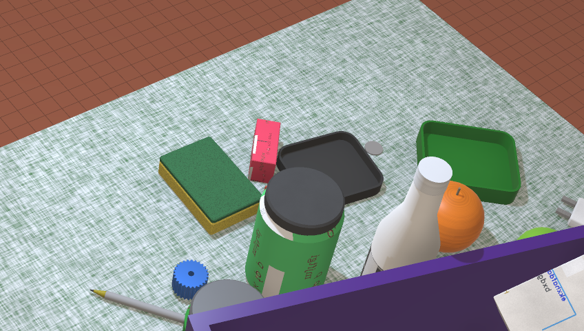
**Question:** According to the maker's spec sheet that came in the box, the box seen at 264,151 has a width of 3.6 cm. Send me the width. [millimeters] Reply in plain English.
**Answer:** Edge to edge, the box seen at 264,151 spans 36 mm.

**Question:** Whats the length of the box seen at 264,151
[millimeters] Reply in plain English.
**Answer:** The true length of the box seen at 264,151, not its pixel size, is 95 mm.

